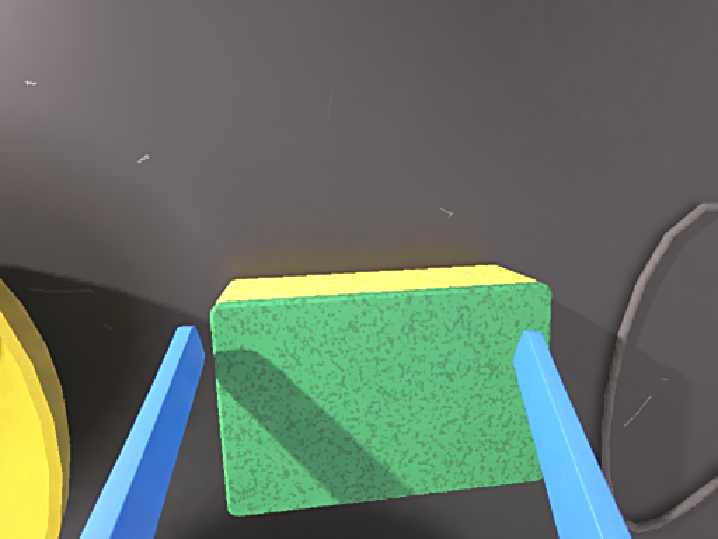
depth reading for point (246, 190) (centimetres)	16.6
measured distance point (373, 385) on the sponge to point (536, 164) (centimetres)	10.4
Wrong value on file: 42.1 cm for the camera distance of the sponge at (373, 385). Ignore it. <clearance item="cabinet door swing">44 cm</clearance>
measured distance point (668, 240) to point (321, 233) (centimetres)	13.7
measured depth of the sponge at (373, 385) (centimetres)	14.2
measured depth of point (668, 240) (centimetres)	18.6
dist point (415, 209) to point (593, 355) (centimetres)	9.7
